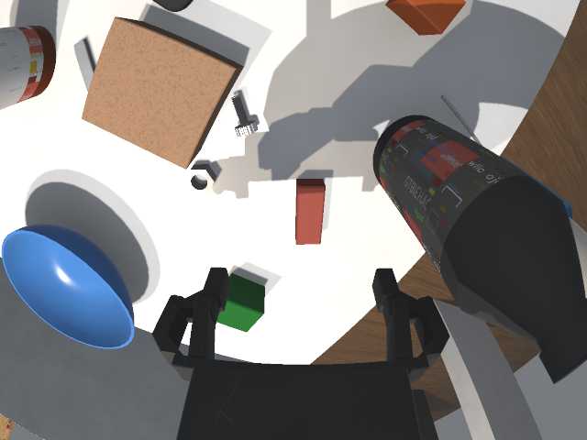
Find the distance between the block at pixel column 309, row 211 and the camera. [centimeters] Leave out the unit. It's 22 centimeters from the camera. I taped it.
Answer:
22
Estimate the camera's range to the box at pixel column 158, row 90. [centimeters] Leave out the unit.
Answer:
13.8
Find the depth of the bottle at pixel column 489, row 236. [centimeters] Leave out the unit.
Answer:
9
